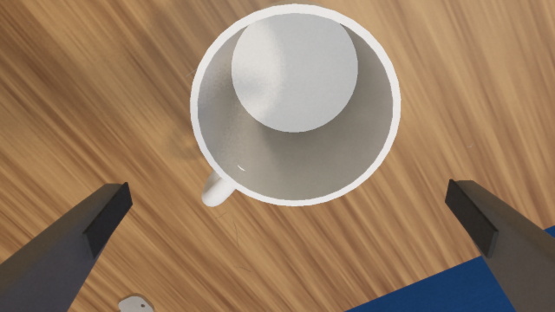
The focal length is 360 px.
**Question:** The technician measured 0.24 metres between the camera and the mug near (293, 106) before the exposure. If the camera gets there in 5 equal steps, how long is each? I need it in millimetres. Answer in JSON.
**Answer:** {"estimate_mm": 48}

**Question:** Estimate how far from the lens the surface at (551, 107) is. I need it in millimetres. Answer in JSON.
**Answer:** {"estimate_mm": 237}

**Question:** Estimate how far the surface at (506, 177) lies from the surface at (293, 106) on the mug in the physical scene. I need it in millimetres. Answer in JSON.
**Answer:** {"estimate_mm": 165}

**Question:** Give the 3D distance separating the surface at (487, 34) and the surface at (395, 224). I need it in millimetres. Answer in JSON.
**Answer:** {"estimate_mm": 148}

